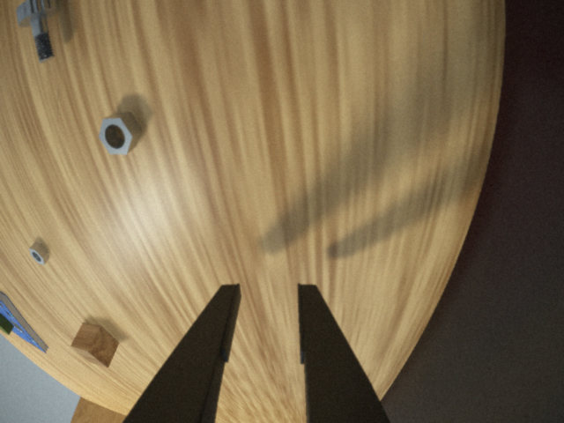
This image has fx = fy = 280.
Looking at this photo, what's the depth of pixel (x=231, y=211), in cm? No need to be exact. 12 centimeters
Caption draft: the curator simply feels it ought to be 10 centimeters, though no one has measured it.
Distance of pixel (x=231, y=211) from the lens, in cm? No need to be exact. 12 centimeters
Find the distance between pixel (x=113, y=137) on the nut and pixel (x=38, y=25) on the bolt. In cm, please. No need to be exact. 6 centimeters
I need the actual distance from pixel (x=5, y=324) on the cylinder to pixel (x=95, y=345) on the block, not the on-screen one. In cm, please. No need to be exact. 31 centimeters
